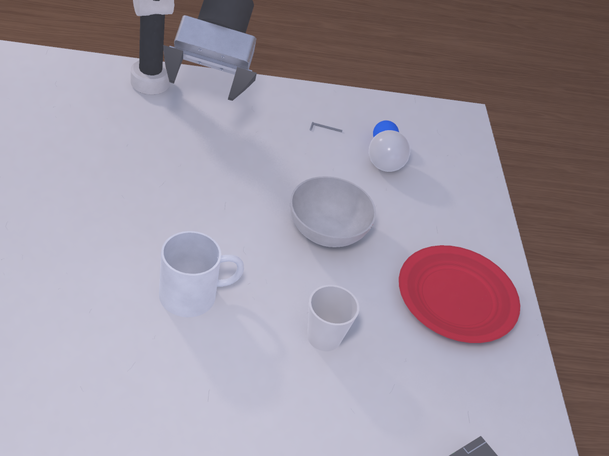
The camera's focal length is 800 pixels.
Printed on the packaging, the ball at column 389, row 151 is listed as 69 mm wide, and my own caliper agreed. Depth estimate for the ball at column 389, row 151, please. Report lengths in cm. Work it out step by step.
Actual span ≈ 6.9 cm (given)
Opposite edges: (369, 150), (409, 150)
Span in pixels = 409 - 369 = 40 px
Depth = focal length * actual span / span in pixels = 800 * 6.9 / 40 = 138.0 cm
